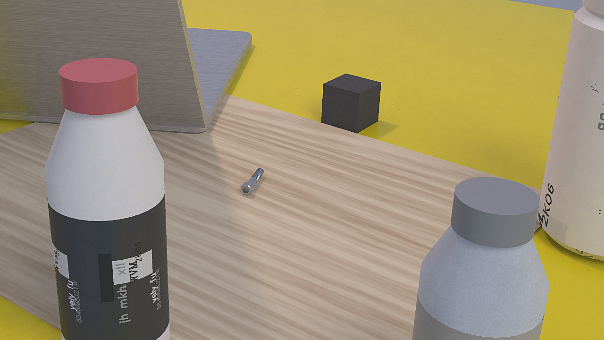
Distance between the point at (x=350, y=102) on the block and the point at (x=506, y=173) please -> about 0.126 metres
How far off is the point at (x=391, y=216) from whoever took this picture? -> about 0.508 metres
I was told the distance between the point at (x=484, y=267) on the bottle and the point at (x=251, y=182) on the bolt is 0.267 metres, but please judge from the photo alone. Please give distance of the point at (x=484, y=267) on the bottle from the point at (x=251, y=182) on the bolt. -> about 0.258 metres
